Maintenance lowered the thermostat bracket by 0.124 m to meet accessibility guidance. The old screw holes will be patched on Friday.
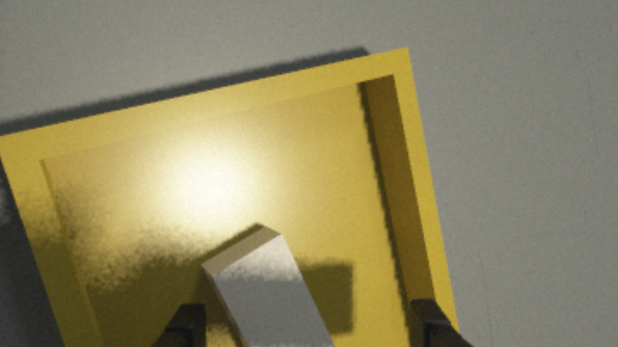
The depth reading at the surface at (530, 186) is 0.222 m.
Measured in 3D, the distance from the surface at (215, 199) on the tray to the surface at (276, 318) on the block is 0.042 m.
